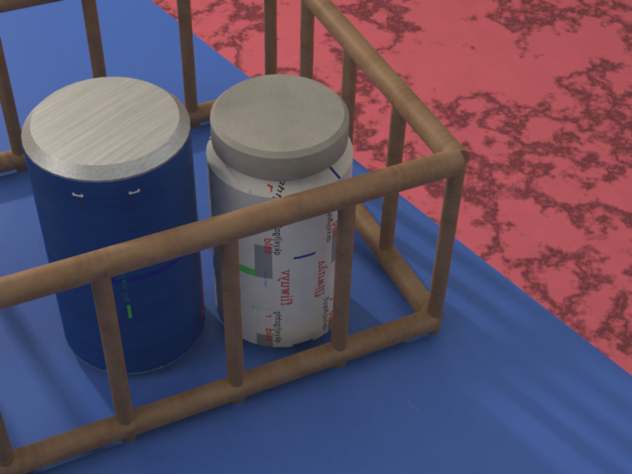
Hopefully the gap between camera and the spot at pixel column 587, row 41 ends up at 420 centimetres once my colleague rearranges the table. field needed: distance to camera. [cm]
212.5 centimetres

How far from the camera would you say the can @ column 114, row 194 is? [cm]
38.2 centimetres

